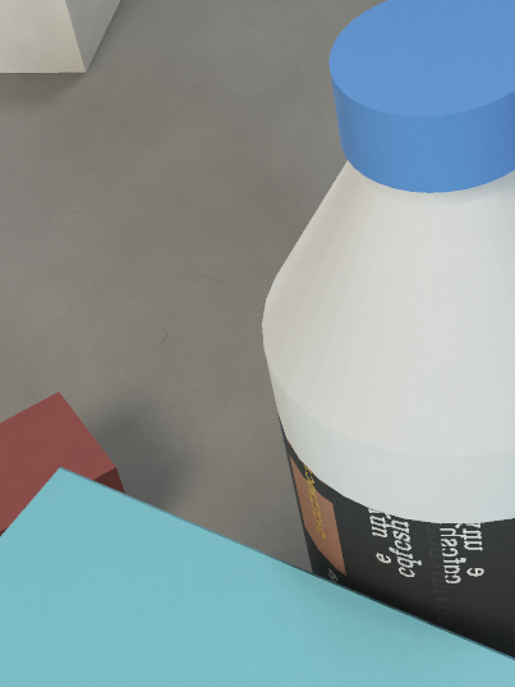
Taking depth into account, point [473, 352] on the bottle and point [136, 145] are 10.9 inches apart.
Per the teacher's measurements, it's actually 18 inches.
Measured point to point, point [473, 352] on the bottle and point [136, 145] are 18 inches apart.
